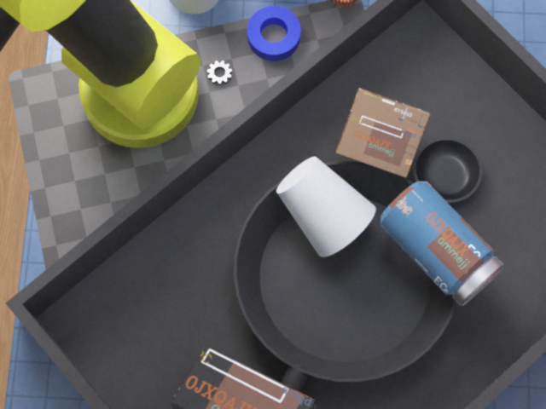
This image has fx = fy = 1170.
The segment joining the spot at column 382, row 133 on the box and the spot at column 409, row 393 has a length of 0.9 feet.
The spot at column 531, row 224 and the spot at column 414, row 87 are 0.7 feet apart.
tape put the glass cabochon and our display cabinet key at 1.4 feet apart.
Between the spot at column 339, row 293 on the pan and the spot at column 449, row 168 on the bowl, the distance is 0.6 feet.
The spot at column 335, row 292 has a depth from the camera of 4.2 feet.
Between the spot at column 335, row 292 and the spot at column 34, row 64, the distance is 3.2 feet.
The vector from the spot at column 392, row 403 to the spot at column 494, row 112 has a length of 1.2 feet.
